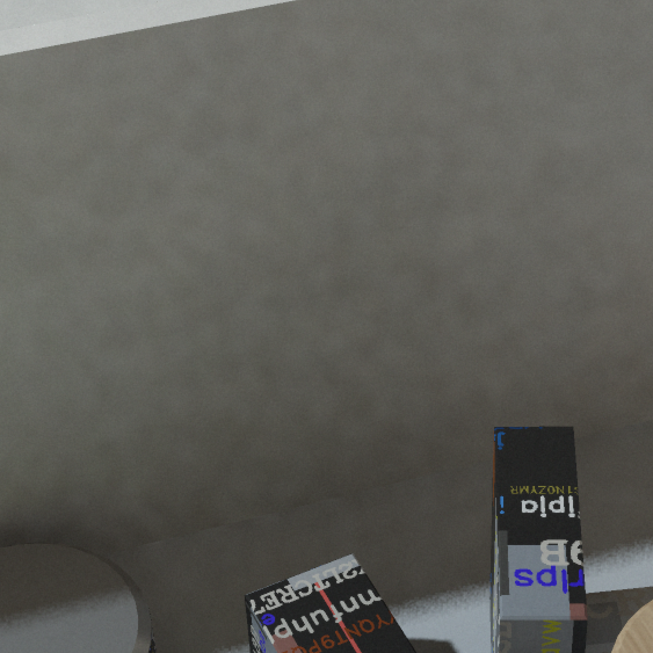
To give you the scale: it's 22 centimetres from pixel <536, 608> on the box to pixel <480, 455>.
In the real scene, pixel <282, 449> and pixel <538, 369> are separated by 13 centimetres, point to point.
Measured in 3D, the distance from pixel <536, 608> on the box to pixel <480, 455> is 22 centimetres.
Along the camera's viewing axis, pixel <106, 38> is 77.2 centimetres out.
